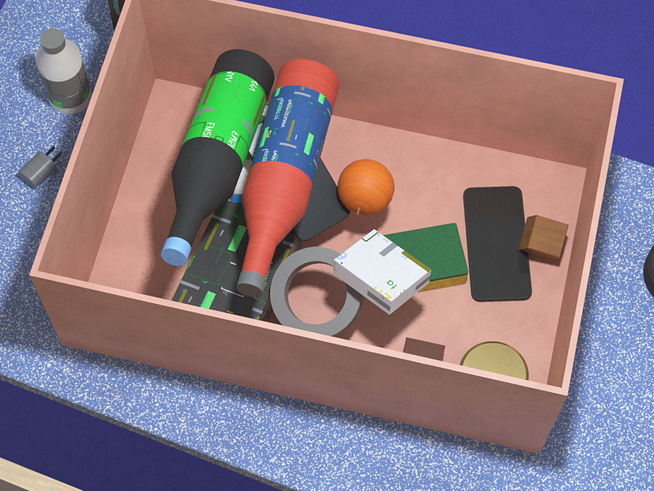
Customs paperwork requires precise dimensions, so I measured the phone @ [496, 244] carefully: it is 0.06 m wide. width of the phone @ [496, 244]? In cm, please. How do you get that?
Physical size = 6.0 cm (as stated)
There's nothing to calculate: the width is 6.0 cm.
